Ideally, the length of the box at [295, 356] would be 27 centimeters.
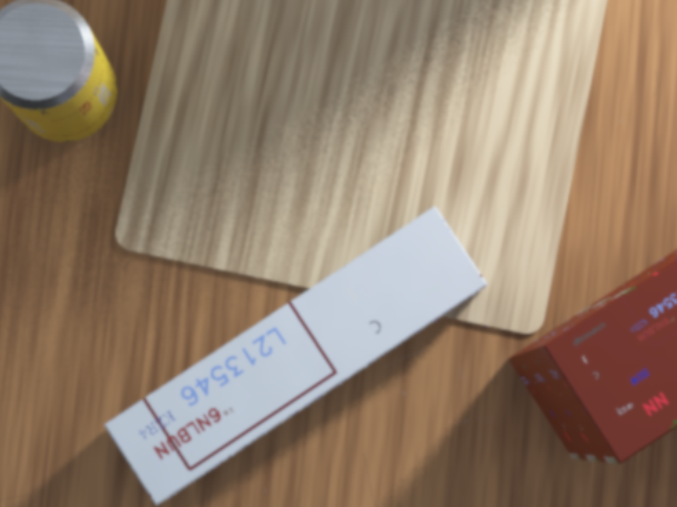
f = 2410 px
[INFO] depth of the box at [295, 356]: 118.3 centimeters
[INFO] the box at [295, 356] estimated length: 19.5 centimeters
